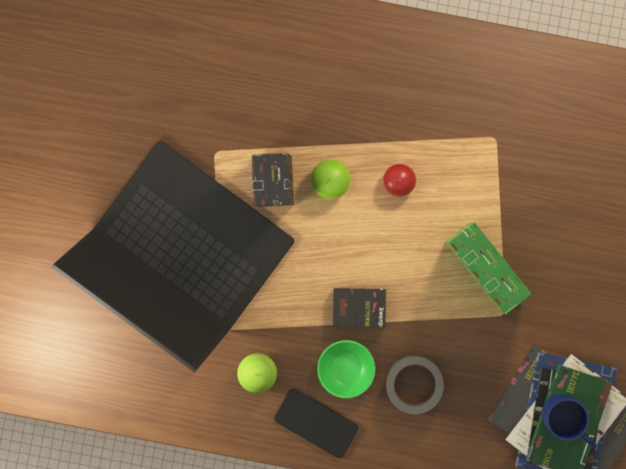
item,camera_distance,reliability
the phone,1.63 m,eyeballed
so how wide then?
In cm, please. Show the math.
Depth ≈ 378.0 cm
Edges: (306, 439), (325, 406)
Apparent span = √((325 − 306)² + (439 − 406)²) = 38 px
Focal length ≈ 2070 px
True span = depth × apparent span / focal length = 378.0 × 38 / 2070 = 6.9 cm
